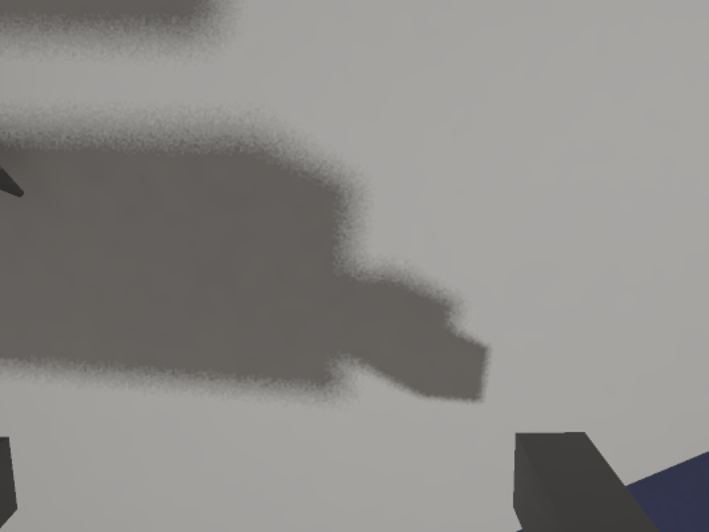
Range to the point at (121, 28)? 137mm
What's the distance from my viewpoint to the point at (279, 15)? 131mm
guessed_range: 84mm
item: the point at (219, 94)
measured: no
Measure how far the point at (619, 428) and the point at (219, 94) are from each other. 117mm
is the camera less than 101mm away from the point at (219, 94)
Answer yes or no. no
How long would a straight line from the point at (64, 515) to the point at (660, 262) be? 176mm
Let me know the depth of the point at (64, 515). 194mm
